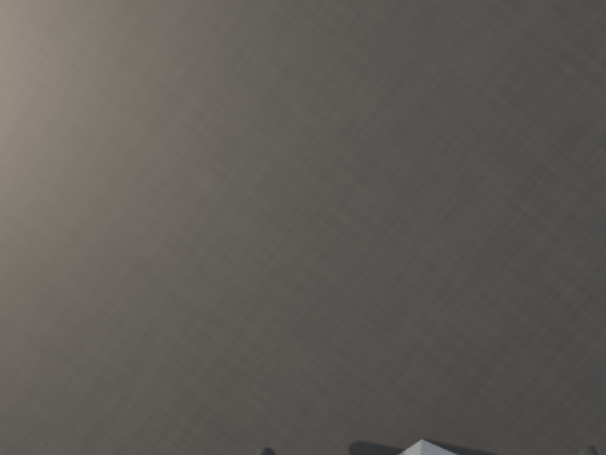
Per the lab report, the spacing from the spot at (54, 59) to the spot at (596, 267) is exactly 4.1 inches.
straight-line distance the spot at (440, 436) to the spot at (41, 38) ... 4 inches
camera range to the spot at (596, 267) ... 5 inches
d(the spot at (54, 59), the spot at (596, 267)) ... 4.1 inches
